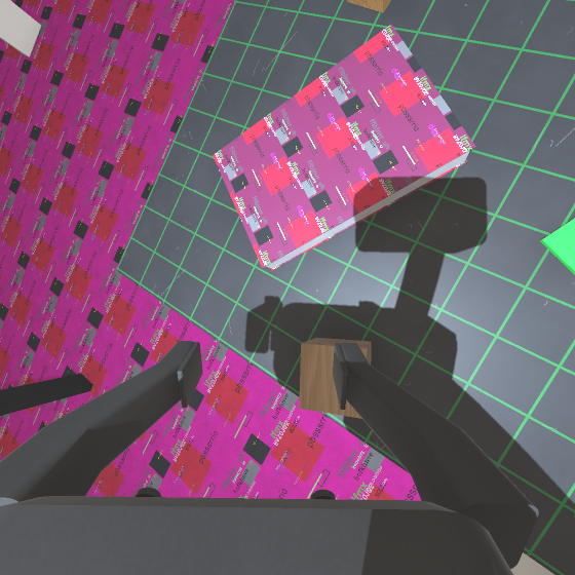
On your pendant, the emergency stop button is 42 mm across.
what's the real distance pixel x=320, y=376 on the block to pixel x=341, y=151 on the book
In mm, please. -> about 201 mm
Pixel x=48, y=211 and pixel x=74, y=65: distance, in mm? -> about 803 mm
